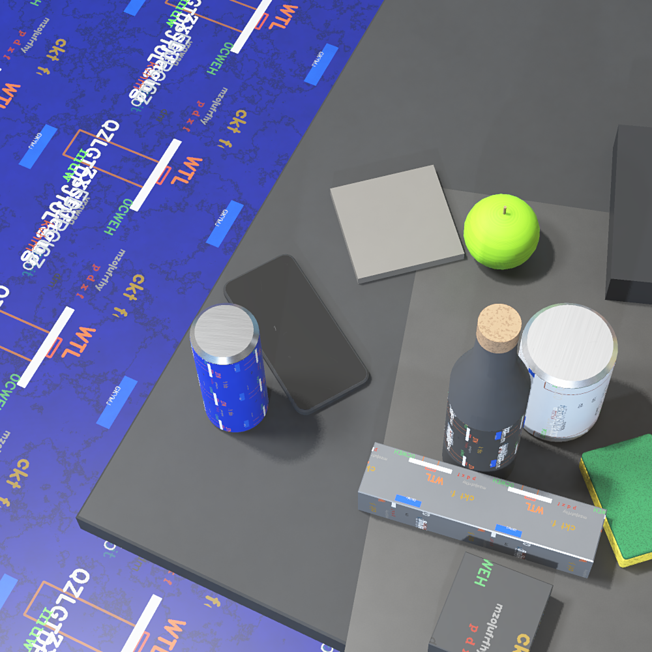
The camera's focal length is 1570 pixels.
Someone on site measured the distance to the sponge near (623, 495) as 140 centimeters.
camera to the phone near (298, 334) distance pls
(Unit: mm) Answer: 1505 millimetres.
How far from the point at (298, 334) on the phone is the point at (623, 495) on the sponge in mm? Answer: 340 millimetres.
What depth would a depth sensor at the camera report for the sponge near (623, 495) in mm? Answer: 1400 millimetres.
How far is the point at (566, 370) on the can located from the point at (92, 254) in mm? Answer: 1482 millimetres.
